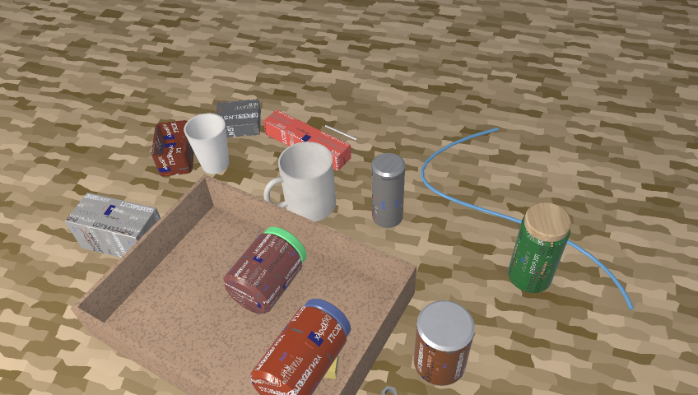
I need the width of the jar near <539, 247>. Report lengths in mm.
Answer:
65 millimeters.
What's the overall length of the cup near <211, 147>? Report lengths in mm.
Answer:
108 millimeters.
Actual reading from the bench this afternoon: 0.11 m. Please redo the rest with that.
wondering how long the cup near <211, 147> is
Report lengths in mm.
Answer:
110 millimeters.
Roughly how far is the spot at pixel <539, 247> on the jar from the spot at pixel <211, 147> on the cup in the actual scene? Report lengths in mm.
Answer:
594 millimeters.
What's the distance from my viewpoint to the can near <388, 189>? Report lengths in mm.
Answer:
953 millimeters.
